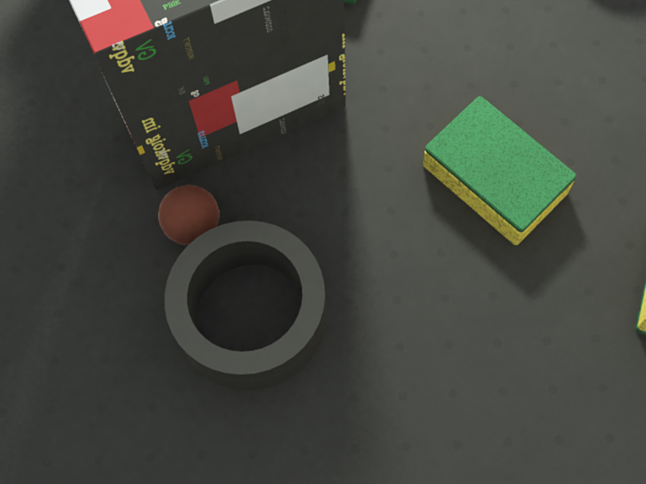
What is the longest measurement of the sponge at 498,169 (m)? Roughly 0.095 meters at its longest.
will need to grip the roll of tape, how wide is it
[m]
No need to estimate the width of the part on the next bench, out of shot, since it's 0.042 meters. roughly 0.104 meters
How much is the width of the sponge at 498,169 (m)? That'd be about 0.066 meters.
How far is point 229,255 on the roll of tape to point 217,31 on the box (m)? About 0.168 meters, straight-line.
